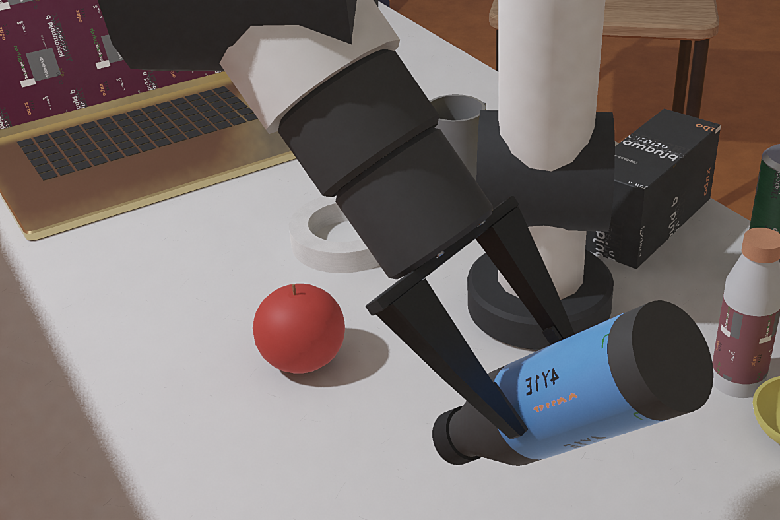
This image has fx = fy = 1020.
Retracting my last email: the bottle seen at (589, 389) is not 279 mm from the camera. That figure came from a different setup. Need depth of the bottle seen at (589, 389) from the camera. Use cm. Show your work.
True size: about 4.9 cm
Opposite edges: (553, 344), (587, 444)
Size in pixels = sqrt((587 - 553)^2 + (444 - 344)^2) = 106 px
Distance = focal length * true size / size in pixels = 1020 * 4.9 / 106 = 47.2 cm
